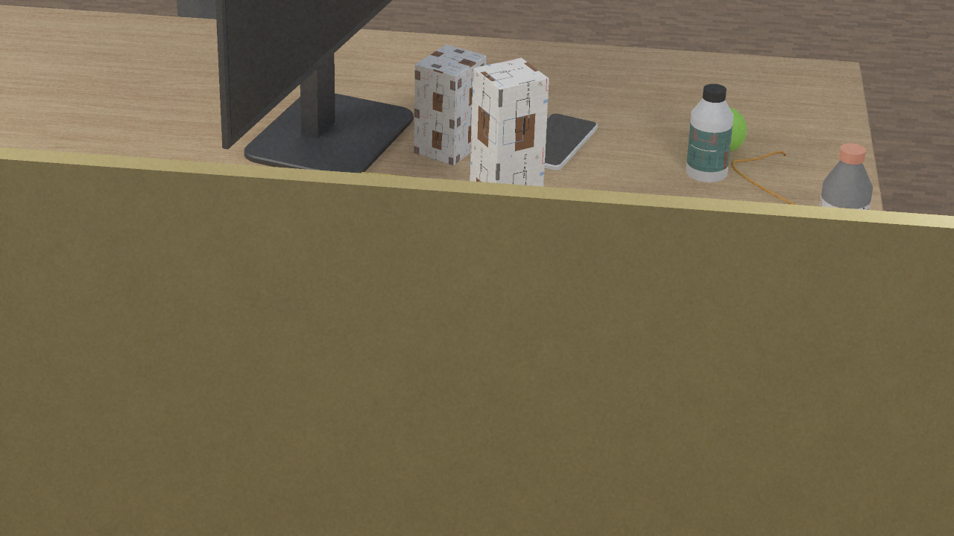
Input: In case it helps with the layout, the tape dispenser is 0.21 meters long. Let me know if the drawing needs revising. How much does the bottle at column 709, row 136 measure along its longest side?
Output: 0.13 meters
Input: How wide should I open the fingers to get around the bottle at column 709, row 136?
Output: 0.06 meters
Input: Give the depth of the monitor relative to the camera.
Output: 2.43 meters
